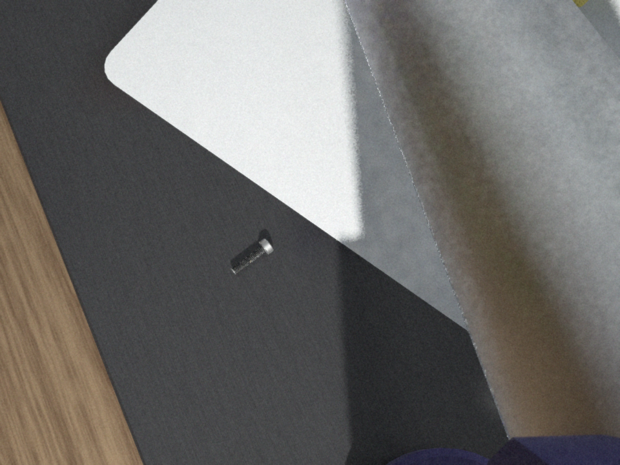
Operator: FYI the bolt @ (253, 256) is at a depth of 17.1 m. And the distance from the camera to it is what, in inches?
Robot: Roughly 17.1 in. The 17.1 m figure must have the wrong number or unit.
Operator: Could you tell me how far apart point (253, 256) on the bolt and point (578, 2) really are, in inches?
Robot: ~11 in
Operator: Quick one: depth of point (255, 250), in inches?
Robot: ~17.1 in
